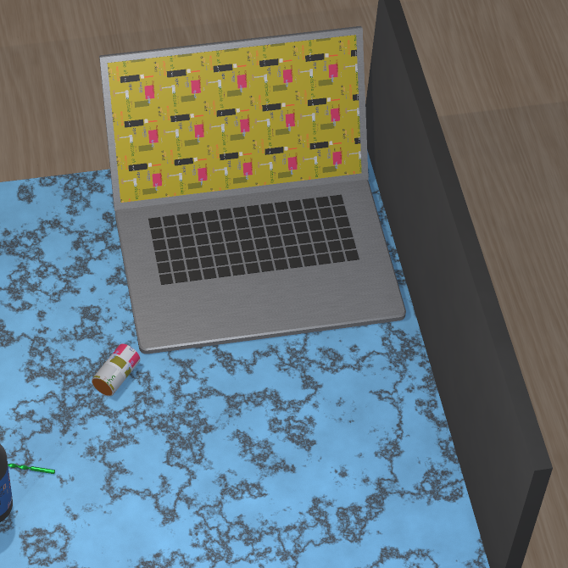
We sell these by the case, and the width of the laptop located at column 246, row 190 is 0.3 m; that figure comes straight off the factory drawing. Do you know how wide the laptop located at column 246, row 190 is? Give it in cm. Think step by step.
Real span = 30.0 cm (given)
Answer: 30.0 cm
